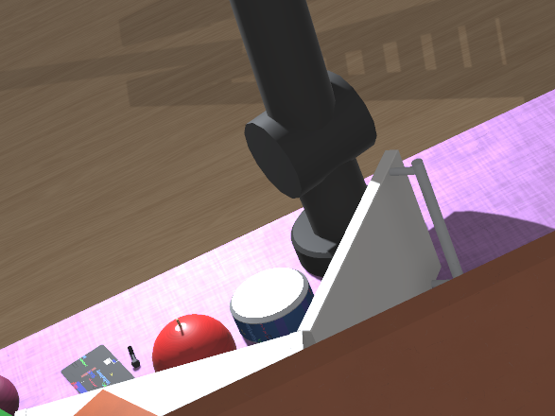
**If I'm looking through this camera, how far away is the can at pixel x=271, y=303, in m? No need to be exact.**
1.8 m.

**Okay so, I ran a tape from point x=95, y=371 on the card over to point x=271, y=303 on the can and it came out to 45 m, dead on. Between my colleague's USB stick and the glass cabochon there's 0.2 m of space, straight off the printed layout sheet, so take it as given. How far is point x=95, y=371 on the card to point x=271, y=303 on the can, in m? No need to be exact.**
Roughly 0.2 m. The 45 m figure must have the wrong number or unit.

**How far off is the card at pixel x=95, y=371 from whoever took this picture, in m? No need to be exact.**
1.9 m.

